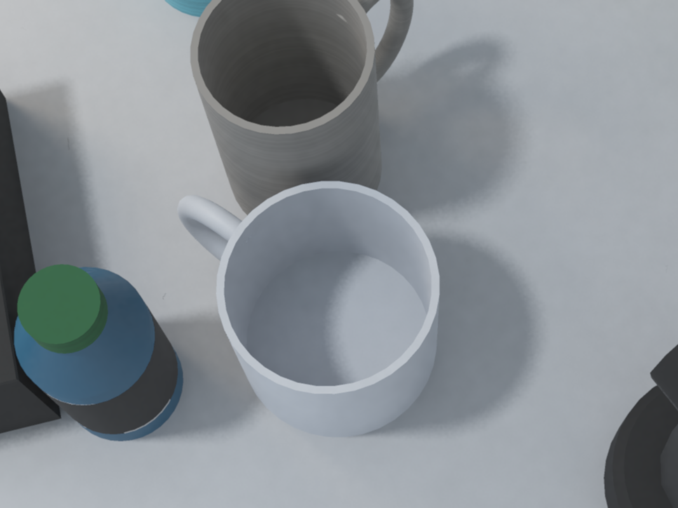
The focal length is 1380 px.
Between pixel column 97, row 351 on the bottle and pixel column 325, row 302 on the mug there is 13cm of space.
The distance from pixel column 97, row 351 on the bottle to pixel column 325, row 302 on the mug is 13cm.
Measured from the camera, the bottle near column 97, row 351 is 51cm away.
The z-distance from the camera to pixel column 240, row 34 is 56cm.
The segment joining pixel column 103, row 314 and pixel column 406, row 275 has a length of 15cm.
